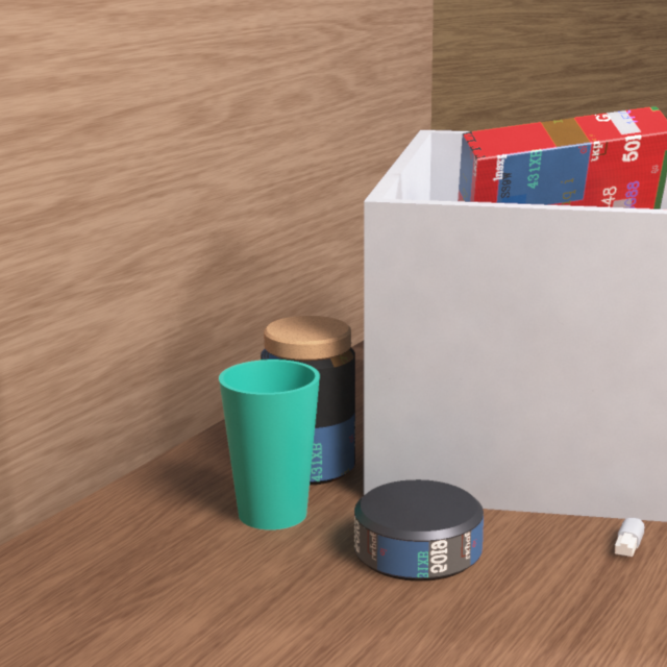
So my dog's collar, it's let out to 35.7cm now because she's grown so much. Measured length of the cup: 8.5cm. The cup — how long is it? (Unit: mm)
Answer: 85
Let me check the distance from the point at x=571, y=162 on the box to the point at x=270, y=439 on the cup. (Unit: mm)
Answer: 221
